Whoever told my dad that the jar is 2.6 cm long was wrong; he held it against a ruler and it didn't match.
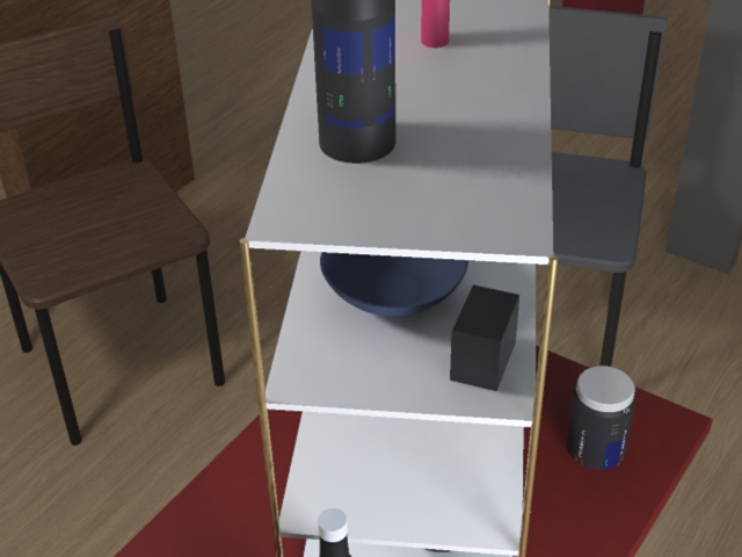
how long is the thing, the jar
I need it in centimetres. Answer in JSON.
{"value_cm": 14.5}

